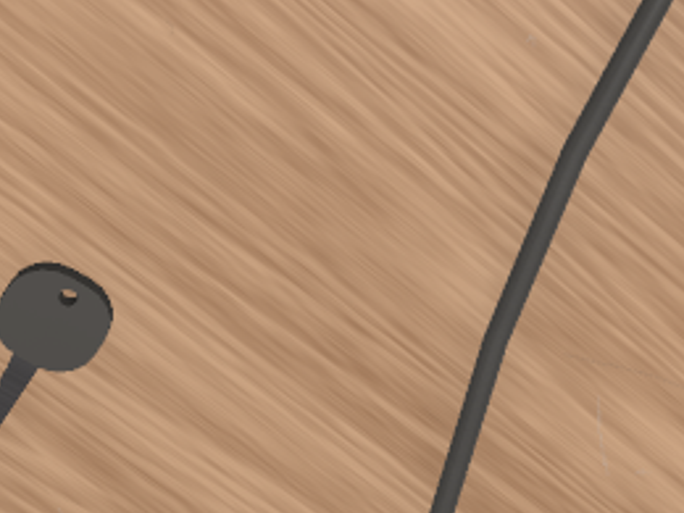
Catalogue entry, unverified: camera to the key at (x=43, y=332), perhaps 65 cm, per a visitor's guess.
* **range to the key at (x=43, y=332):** 40.2 cm.
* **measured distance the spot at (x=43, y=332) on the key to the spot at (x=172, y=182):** 4.5 cm.
